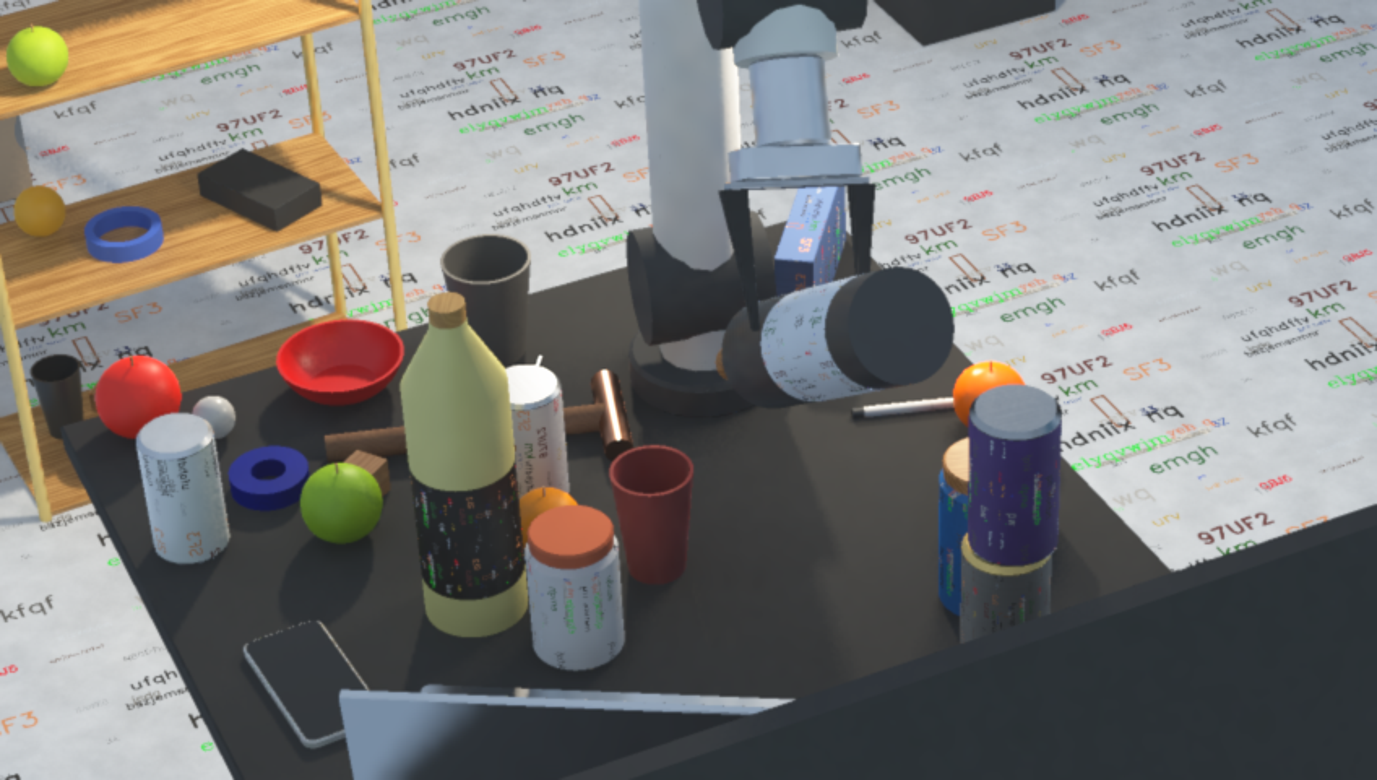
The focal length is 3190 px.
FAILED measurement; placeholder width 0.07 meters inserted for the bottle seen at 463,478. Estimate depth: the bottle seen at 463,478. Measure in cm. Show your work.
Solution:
Real span ≈ 8.8 cm
Endpoints: (409, 470), (515, 458)
Span in pixels = √((515 - 409)² + (470 - 458)²) = 107 px
Depth = focal length × real span / span in pixels = 3190 × 8.8 / 107 = 262.4 cm
